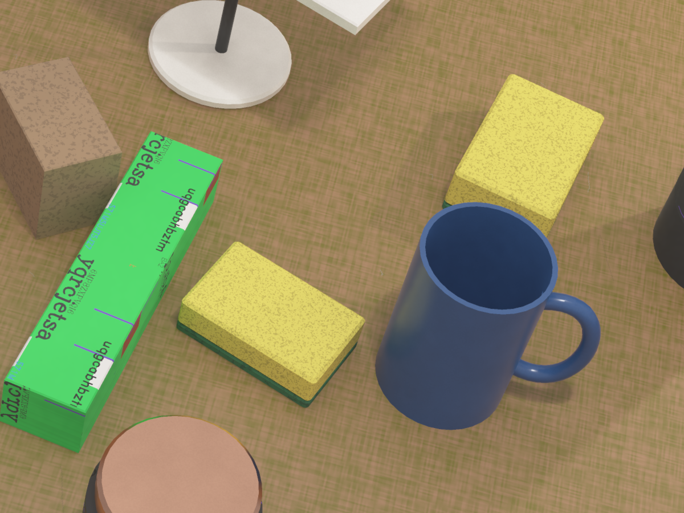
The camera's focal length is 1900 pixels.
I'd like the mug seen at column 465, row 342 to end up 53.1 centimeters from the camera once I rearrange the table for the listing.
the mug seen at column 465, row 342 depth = 98.6 centimeters
